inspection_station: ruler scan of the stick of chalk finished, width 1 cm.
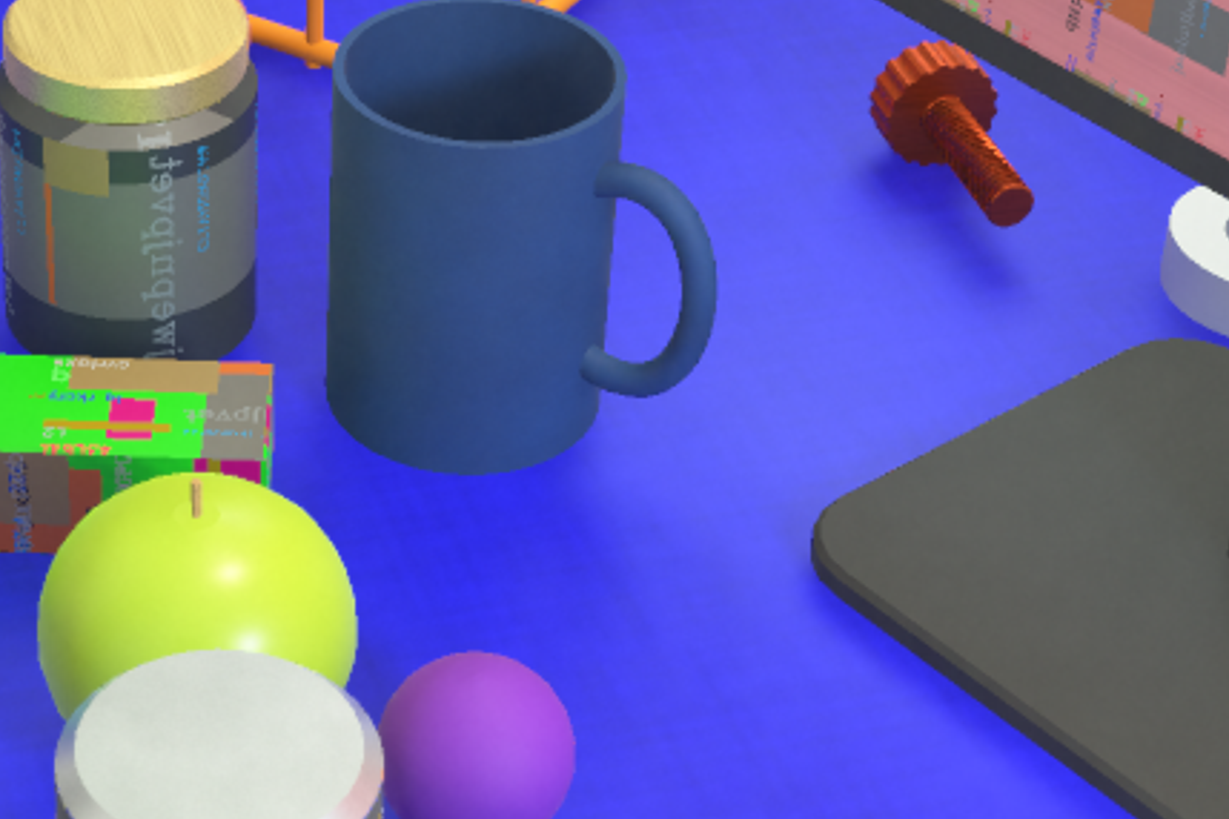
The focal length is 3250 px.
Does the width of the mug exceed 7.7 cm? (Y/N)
Y
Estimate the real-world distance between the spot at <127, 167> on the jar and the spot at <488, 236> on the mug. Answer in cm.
Approx. 10.4 cm
